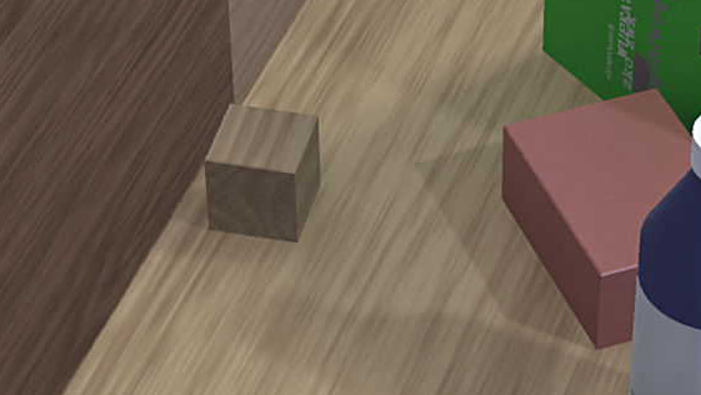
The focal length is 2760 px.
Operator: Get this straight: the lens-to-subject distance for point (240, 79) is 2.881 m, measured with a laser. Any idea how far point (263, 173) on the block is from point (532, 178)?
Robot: Roughly 0.138 m
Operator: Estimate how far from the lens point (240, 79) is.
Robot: 2.881 m
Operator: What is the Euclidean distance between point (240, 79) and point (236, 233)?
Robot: Roughly 1.447 m
